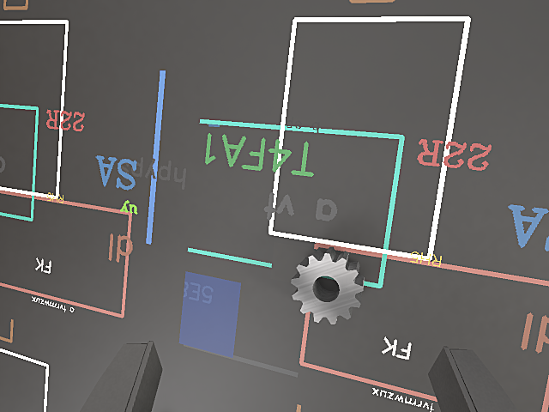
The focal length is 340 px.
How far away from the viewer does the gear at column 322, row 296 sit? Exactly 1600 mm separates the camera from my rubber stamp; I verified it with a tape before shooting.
In camera coordinates, the gear at column 322, row 296 has a depth of 183 mm.
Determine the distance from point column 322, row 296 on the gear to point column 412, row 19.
In the real scene, point column 322, row 296 on the gear and point column 412, row 19 are separated by 150 mm, point to point.
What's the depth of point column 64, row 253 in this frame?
Seen from the camera, point column 64, row 253 lies at a depth of 245 mm.
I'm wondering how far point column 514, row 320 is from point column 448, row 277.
The distance from point column 448, row 277 to point column 514, row 320 is 36 mm.
